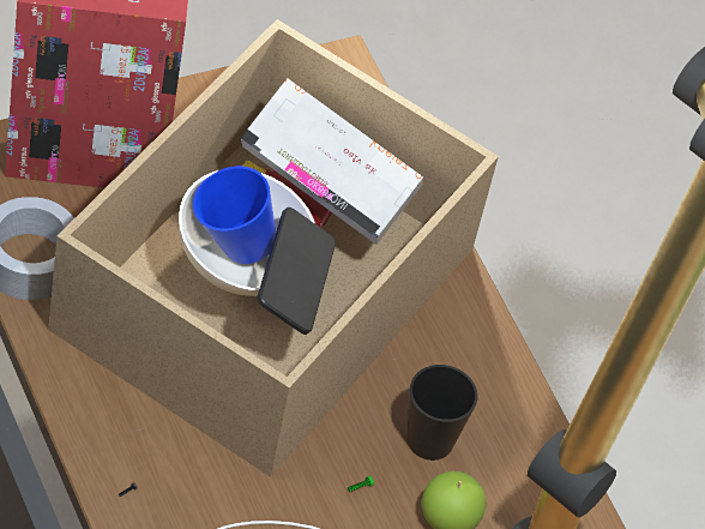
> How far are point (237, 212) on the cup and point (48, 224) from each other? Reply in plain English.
The 3D distance between point (237, 212) on the cup and point (48, 224) comes to 0.22m.
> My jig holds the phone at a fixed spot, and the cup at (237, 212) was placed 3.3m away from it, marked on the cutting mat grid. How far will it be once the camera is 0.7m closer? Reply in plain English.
That would be 2.6m.
